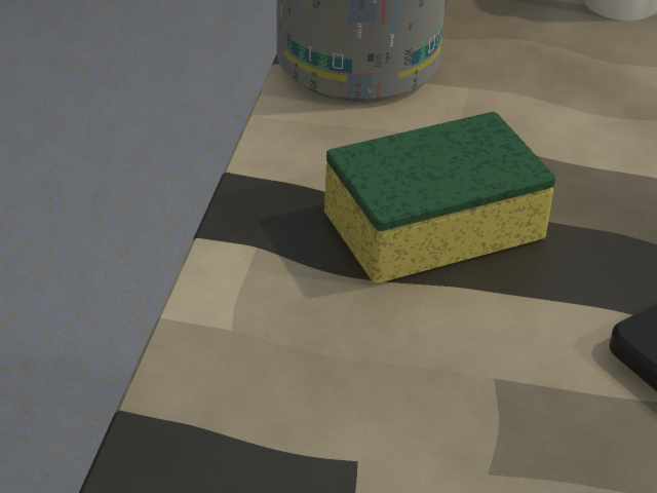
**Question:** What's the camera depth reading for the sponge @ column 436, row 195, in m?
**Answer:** 0.588

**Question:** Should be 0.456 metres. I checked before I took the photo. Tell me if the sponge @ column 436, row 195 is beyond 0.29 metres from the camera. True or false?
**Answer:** true

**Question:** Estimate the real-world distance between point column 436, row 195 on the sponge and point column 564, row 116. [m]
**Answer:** 0.112

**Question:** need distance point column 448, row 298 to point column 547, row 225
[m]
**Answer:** 0.056

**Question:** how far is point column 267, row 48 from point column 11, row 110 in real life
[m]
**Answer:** 0.324

